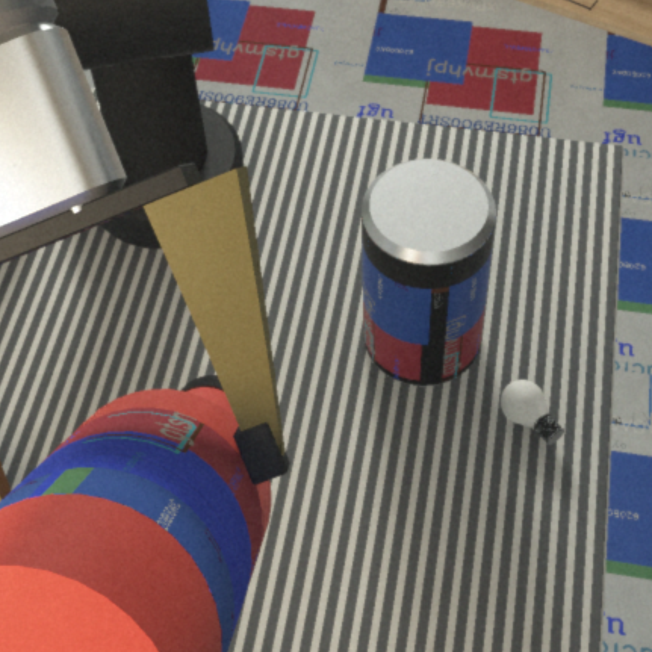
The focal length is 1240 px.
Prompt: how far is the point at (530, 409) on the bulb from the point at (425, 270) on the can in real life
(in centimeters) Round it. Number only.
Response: 11

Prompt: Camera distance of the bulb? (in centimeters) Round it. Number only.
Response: 65

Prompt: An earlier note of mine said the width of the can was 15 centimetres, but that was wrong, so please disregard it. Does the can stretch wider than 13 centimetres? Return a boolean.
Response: false

